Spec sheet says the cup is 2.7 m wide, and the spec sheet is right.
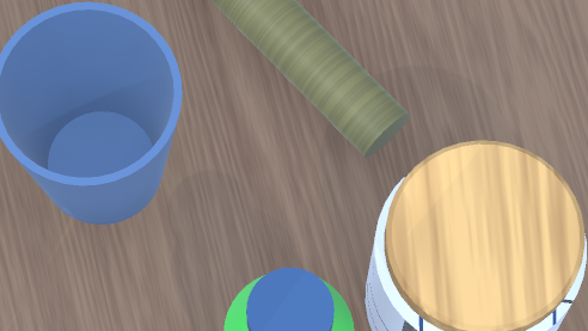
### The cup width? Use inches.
2.7 m can't be right. It looks like about 2.7 inches.

